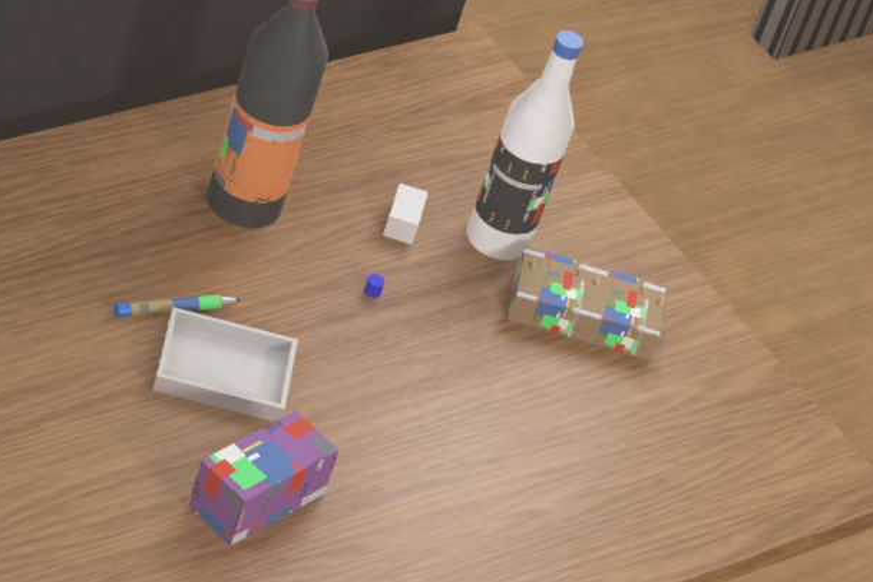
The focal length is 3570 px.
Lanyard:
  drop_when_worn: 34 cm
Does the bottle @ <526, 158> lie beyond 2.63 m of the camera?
Yes.
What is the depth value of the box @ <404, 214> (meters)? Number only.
4.08
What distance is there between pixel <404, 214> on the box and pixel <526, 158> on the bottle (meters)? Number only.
0.16
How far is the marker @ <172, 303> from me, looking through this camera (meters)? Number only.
3.91
